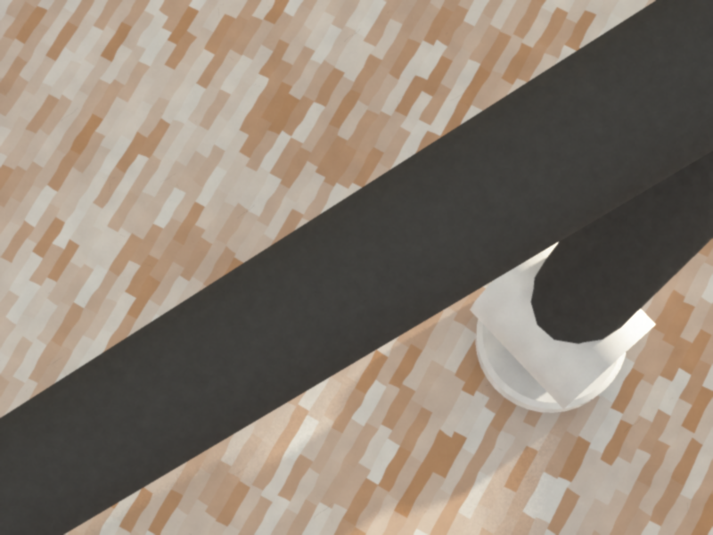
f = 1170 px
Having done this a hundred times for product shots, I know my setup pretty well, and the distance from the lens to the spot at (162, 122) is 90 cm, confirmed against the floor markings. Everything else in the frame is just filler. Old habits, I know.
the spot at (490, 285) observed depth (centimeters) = 72.3
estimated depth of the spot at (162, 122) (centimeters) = 90
